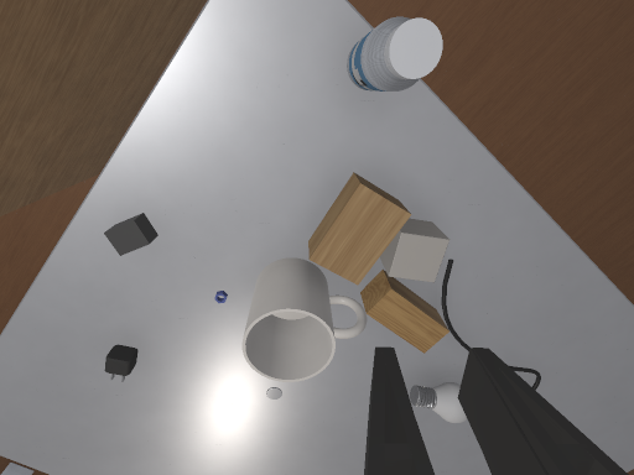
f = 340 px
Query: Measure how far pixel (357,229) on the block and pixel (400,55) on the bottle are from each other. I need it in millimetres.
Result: 168
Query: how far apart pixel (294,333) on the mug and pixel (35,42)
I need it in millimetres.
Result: 616
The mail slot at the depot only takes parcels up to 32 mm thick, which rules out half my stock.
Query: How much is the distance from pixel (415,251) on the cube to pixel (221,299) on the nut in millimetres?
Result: 229
